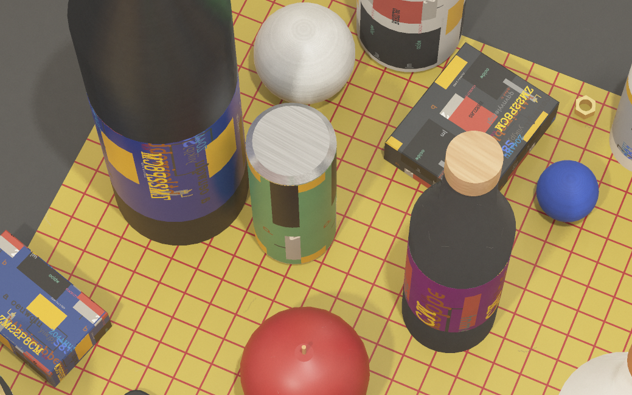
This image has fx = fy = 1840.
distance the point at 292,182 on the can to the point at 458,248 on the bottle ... 4.3 inches
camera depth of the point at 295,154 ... 41.9 inches
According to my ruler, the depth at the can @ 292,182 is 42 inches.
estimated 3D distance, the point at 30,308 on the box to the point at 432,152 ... 10.8 inches
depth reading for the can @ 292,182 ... 42 inches
